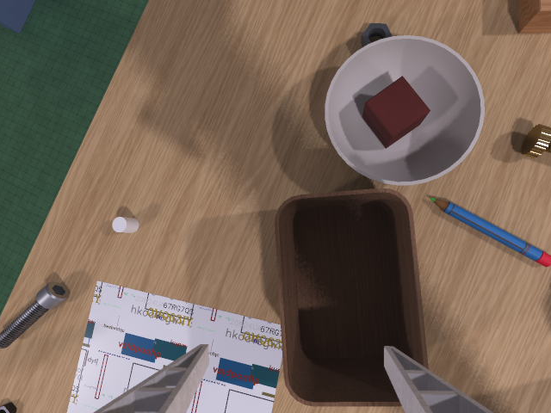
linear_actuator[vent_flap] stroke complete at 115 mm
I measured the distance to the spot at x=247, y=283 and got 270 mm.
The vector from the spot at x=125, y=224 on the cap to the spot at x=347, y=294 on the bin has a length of 187 mm.
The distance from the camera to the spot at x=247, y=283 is 270 mm.
